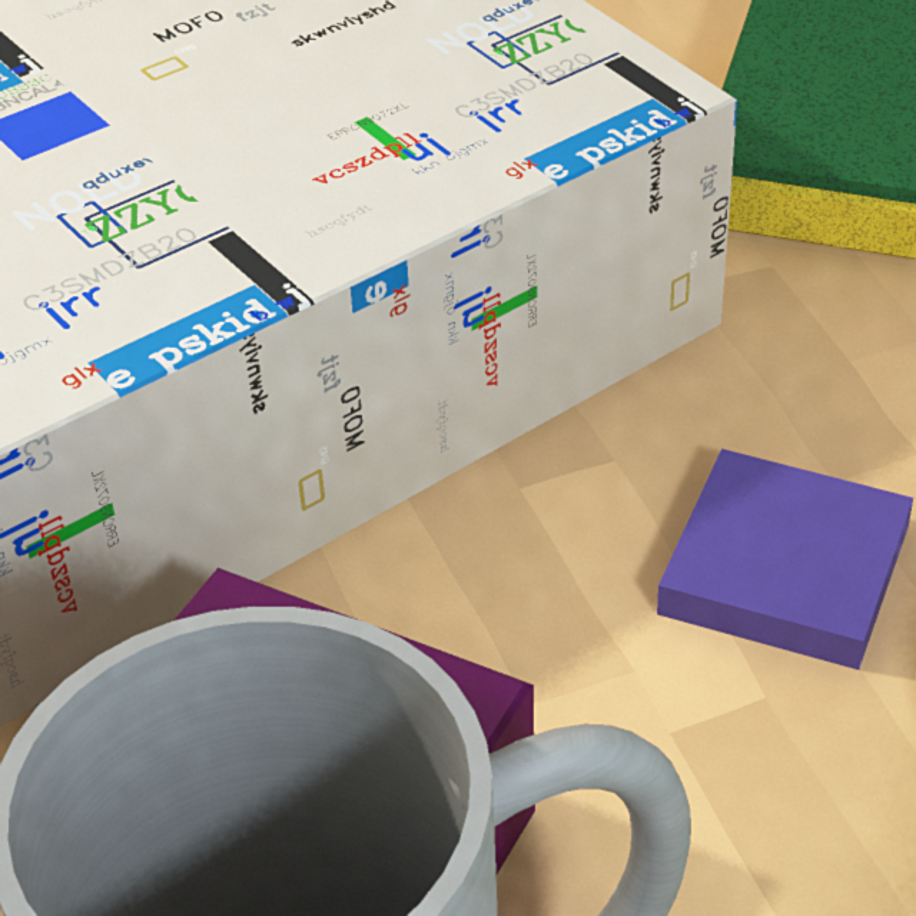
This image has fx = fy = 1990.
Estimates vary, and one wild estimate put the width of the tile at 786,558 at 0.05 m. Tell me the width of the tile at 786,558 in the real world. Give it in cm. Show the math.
Depth ~ 44.5 cm
Edges: (684, 528), (887, 584)
Span in the image = sqrt((887 - 684)**2 + (584 - 528)**2) = 211 px
Real span = depth * span in the image / focal length = 44.5 * 211 / 1990 = 4.7 cm
